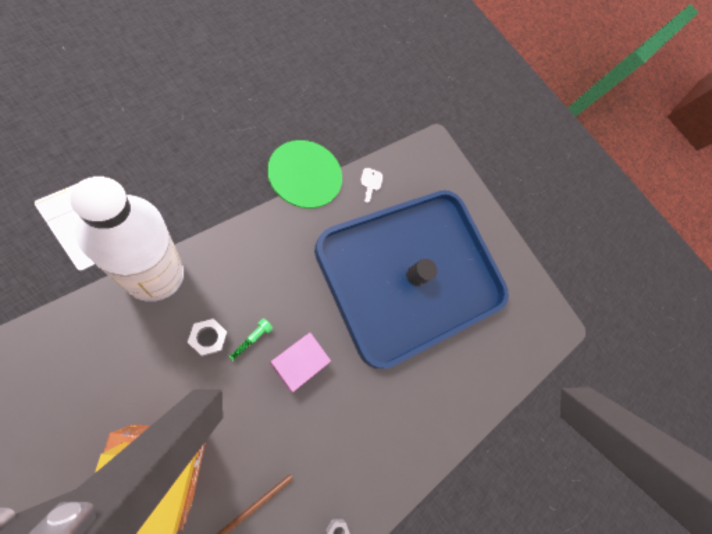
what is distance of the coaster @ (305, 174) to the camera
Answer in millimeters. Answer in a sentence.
The z-distance from the camera to the coaster @ (305, 174) is 479mm.
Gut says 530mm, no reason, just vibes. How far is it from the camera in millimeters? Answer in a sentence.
The coaster @ (305, 174) is at a depth of 479mm.
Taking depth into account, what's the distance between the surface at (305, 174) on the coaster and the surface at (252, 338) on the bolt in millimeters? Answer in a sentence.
From the surface at (305, 174) on the coaster to the surface at (252, 338) on the bolt it is 211mm.
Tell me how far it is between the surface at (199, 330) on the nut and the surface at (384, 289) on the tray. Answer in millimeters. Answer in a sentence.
The Euclidean distance from the surface at (199, 330) on the nut to the surface at (384, 289) on the tray measures 212mm.
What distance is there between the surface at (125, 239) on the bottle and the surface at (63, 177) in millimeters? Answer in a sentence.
Between the surface at (125, 239) on the bottle and the surface at (63, 177), the distance is 215mm.
